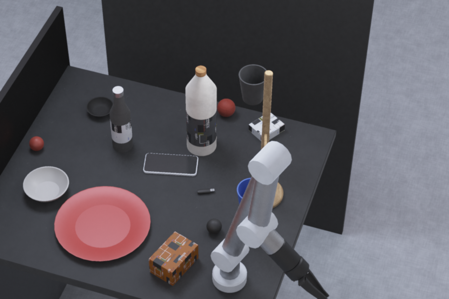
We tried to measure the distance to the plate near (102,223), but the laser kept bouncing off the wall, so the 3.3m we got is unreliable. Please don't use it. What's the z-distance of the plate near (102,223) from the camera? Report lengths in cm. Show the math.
Actual span ≈ 26.4 cm
Endpoints: (54, 223), (149, 223)
Span in the image = 149 - 54 = 95 px
Focal length ≈ 1160 px
Depth = focal length × actual span / span in the image = 1160 × 26.4 / 95 = 322.4 cm
